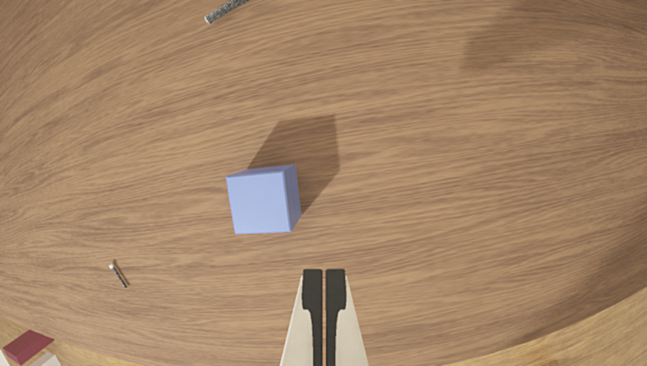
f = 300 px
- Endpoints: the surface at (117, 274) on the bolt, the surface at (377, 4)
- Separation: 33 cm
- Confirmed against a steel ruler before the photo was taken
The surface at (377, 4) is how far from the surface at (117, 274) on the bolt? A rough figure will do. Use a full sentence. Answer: The straight-line distance between the surface at (117, 274) on the bolt and the surface at (377, 4) is 33 cm.
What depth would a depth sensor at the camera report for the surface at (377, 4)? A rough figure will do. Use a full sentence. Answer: The scene depth at the surface at (377, 4) is 18 cm.
